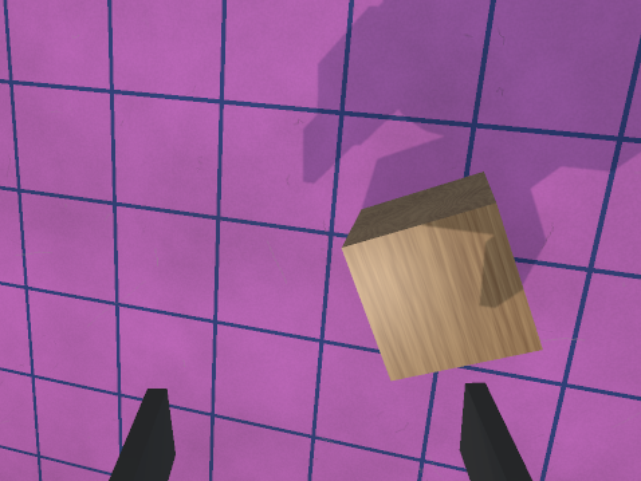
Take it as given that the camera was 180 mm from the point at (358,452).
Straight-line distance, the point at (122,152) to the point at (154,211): 20 mm.
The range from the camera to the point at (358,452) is 180 mm.
